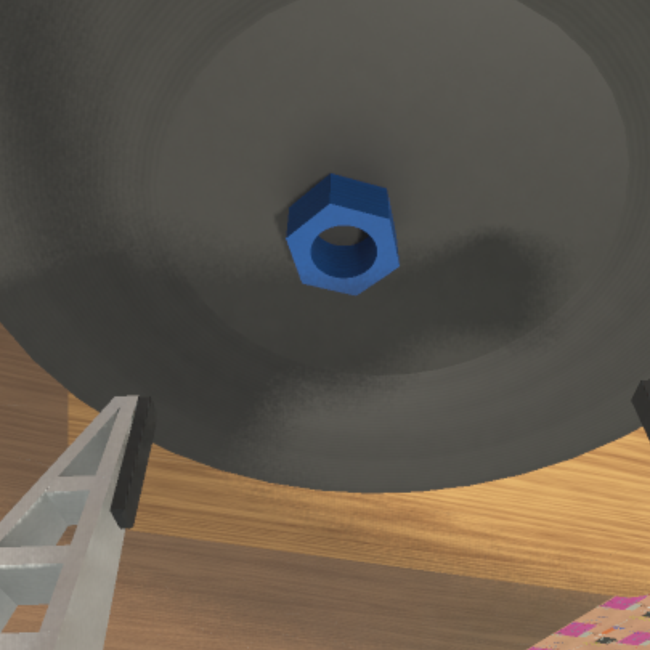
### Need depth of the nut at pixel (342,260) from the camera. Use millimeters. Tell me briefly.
Roughly 167 mm.

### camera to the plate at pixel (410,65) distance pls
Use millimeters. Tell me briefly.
Around 137 mm.

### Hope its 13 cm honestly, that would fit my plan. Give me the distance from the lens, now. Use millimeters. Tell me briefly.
About 137 mm from the camera.

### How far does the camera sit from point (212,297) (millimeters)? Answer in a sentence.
I'd estimate 186 mm.

